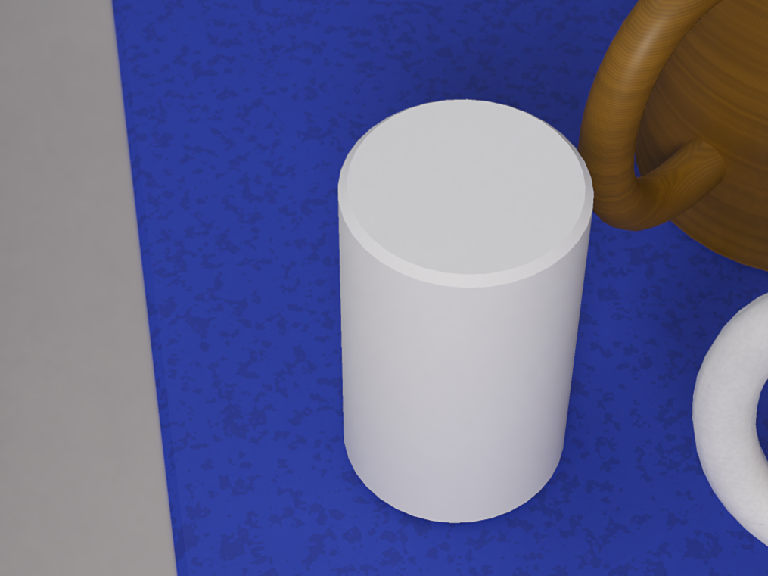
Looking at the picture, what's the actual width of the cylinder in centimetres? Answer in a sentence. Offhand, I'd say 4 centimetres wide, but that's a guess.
I'd put it at 3.9 centimetres.

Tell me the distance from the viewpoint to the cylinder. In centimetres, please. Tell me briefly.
Roughly 30.4 centimetres.

